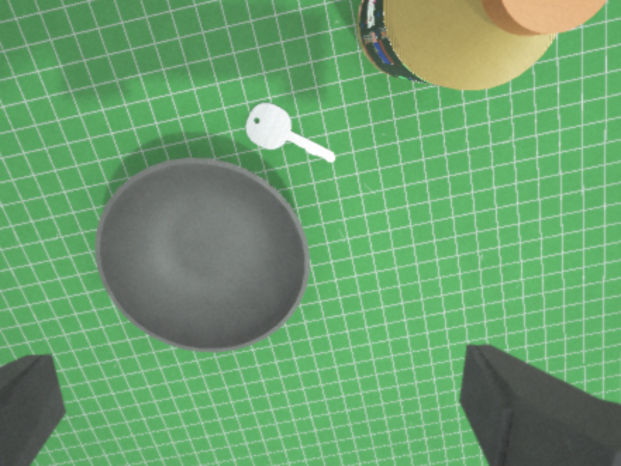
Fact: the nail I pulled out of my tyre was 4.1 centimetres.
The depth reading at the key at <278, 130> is 29 centimetres.
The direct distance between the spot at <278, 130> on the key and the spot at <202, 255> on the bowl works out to 10 centimetres.
